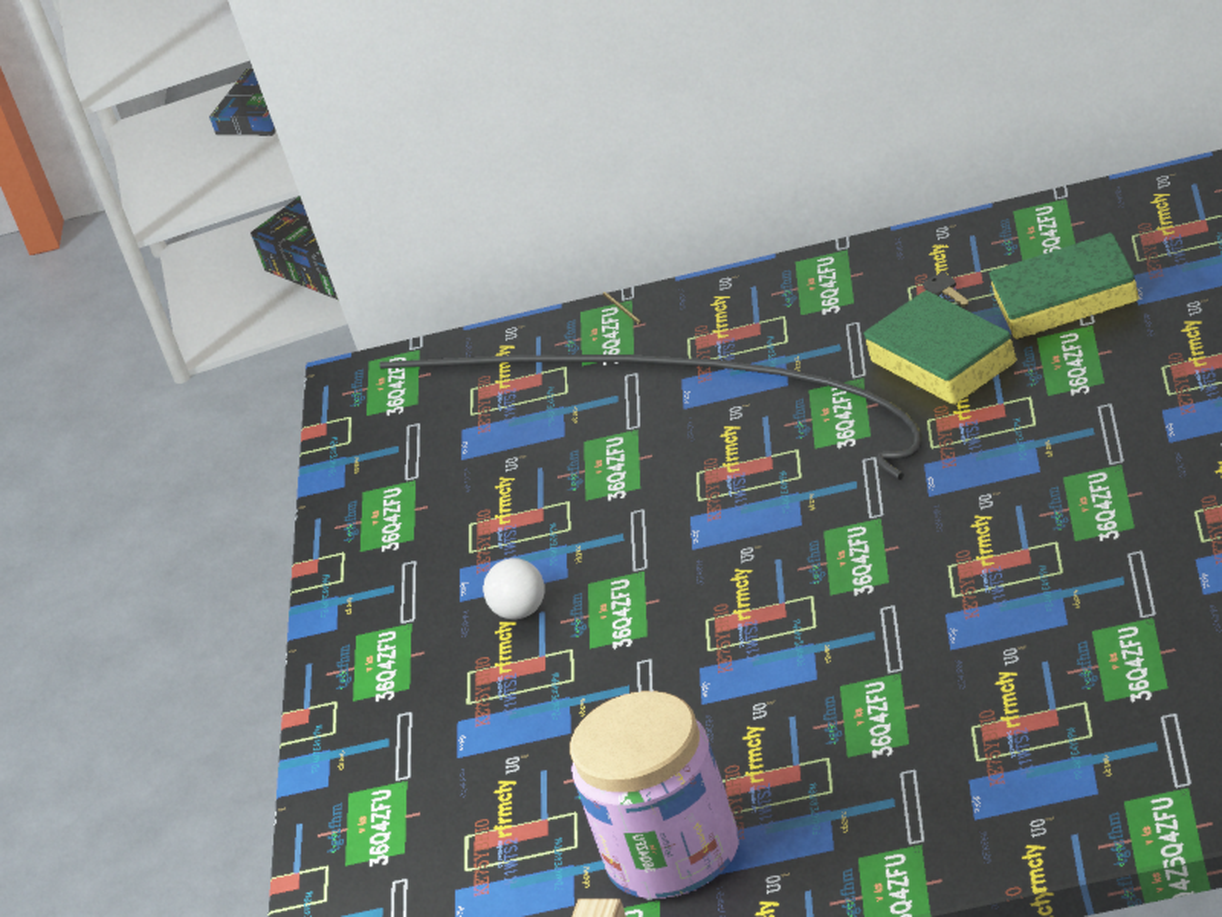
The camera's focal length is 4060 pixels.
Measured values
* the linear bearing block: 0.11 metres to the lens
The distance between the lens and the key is 3 metres.
